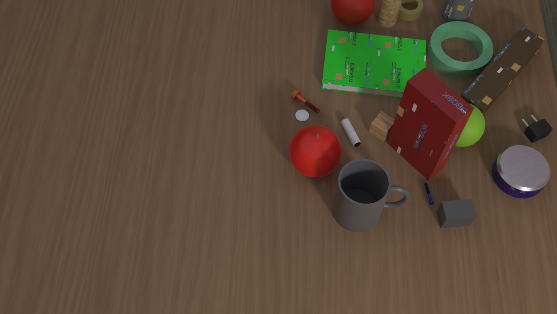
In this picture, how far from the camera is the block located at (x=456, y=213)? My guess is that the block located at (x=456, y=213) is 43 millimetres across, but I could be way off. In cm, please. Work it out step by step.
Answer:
Physical span ≈ 5.7 cm
Opposite edges: (437, 215), (475, 211)
Apparent span = sqrt((475 - 437)^2 + (215 - 211)^2) = 38 px
Focal length ≈ 630 px
Distance = focal length * physical span / apparent span = 630 * 5.7 / 38 = 94.5 cm
